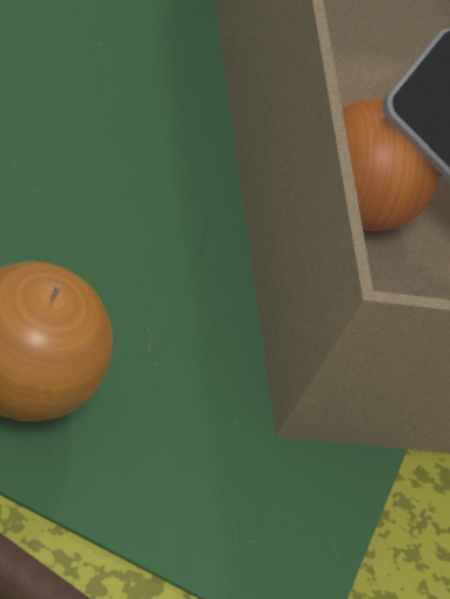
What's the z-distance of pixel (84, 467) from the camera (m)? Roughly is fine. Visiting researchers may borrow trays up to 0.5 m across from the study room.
1.2

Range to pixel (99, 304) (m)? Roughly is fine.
1.2

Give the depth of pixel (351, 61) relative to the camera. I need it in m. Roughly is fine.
1.5

